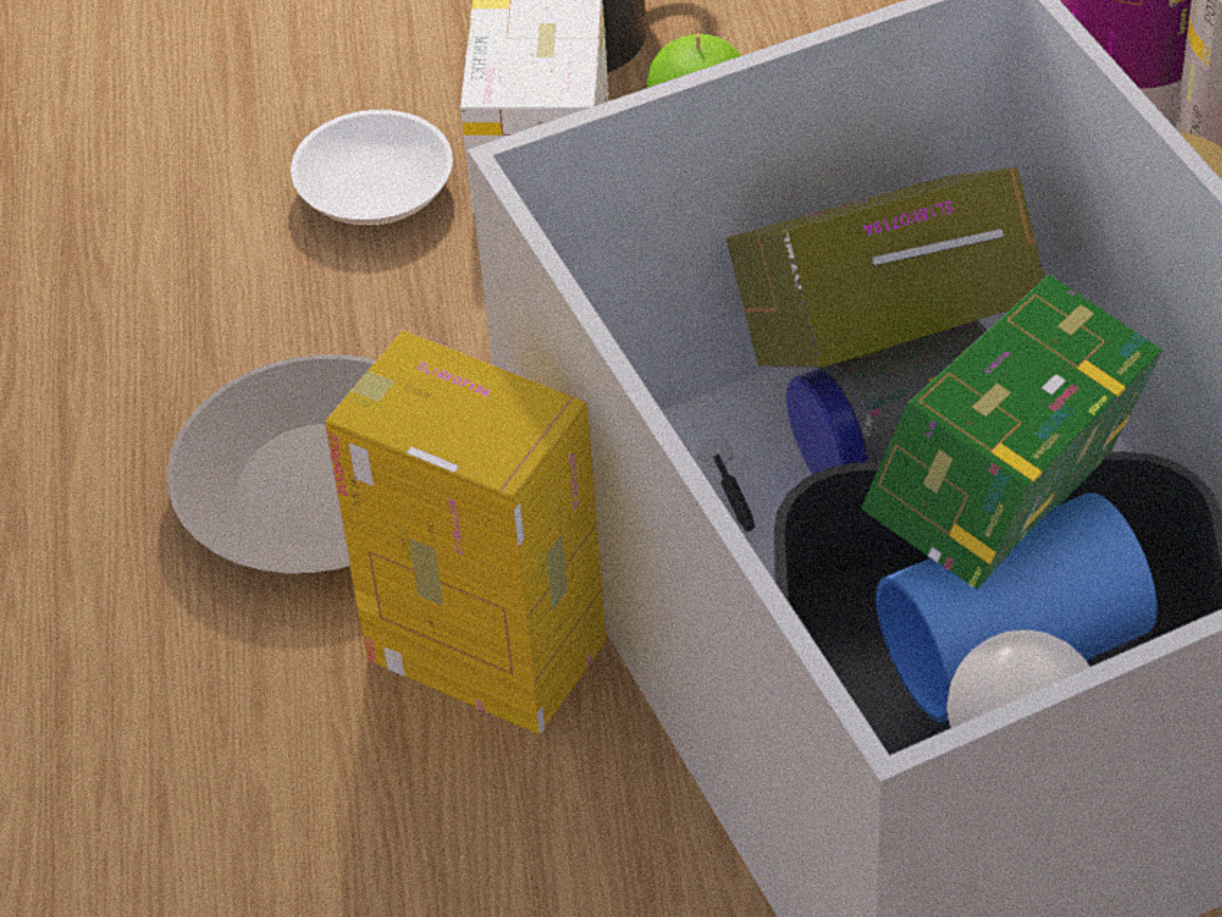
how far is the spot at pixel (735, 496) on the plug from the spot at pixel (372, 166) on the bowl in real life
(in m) 0.33 m
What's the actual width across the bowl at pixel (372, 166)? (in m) 0.09 m
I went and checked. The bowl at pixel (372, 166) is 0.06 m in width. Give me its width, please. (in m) 0.06 m
